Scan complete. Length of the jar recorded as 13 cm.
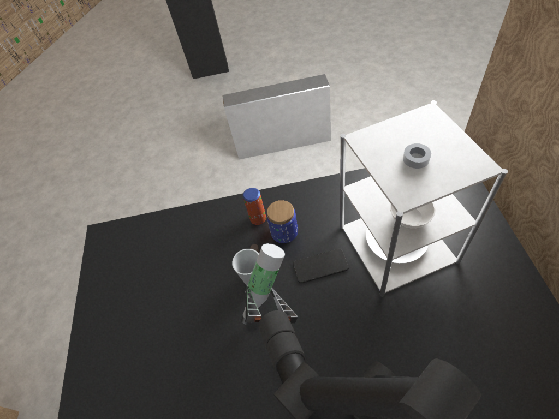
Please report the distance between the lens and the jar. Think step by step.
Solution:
Actual size = 13.0 cm (from the question)
Edge pixels: (278, 200), (286, 242)
Size in the image = √((286 - 278)² + (242 - 200)²) = 43 px
Focal length ≈ 390 px
Depth = focal length · actual size / size in the image = 390 · 13.0 / 43 = 117.9 cm
